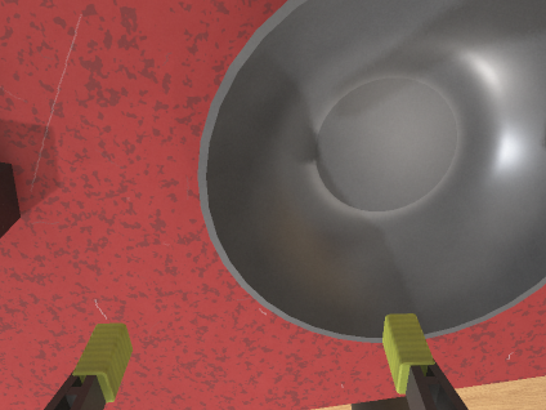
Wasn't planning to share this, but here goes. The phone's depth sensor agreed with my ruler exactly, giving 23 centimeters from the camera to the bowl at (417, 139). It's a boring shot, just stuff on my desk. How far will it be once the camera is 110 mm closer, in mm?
120 mm
